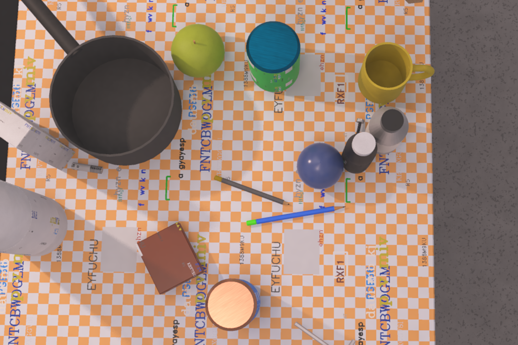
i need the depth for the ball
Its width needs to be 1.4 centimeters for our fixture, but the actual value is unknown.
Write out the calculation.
Physical span ≈ 6.5 cm
Endpoints: (296, 165), (343, 165)
Span in the image = 343 − 296 = 47 px
Focal length ≈ 760 px
Distance from the camera = focal length × physical span ÷ span in the image = 760 × 6.5 ÷ 47 = 105.1 cm
